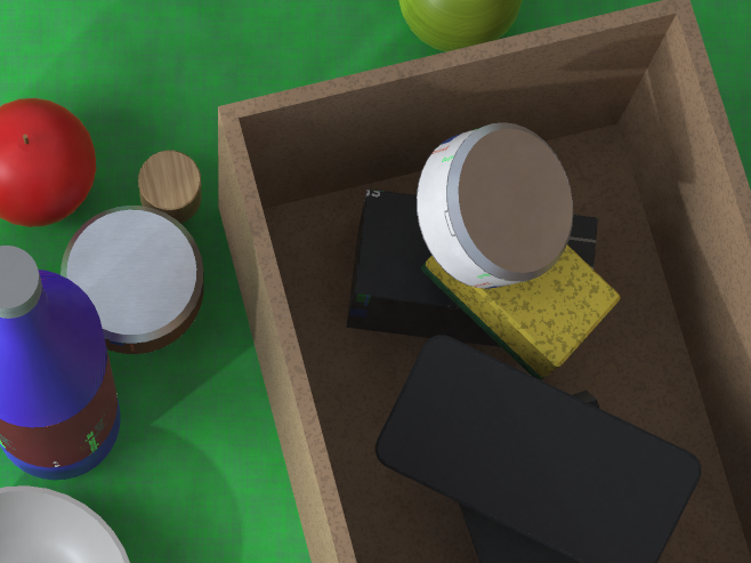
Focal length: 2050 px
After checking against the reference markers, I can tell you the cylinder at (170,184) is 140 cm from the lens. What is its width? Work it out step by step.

Distance from the camera ≈ 140.0 cm (your figure)
Edges: (140, 169), (201, 197)
Size in the image = √((201 − 140)² + (197 − 169)²) = 67 px
Physical size = distance from the camera × size in the image / focal length = 140.0 × 67 / 2050 = 4.6 cm
